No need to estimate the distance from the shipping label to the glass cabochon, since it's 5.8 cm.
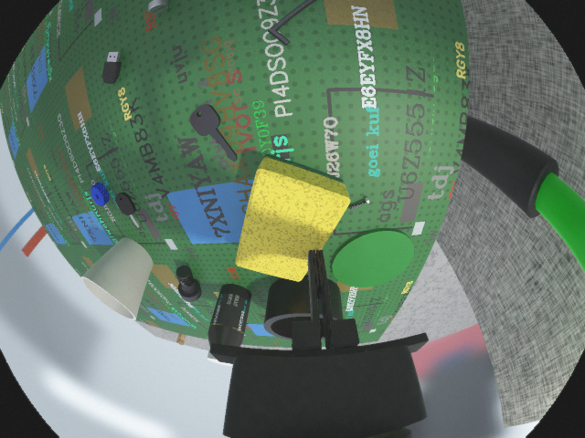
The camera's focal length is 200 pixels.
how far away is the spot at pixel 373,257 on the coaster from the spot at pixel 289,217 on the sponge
11 cm
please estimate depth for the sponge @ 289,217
13 cm
